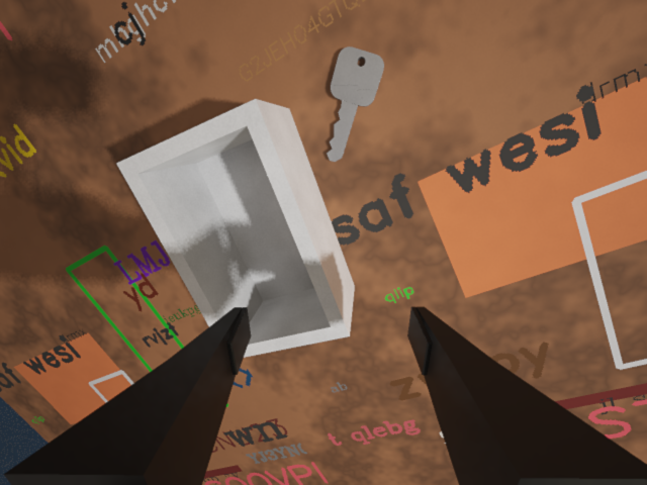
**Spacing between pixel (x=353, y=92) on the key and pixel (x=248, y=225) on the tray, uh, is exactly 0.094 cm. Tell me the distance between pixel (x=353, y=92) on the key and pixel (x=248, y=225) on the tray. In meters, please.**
0.094 cm can't be right. It looks like about 0.094 m.

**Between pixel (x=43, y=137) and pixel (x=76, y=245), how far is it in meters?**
0.071 m

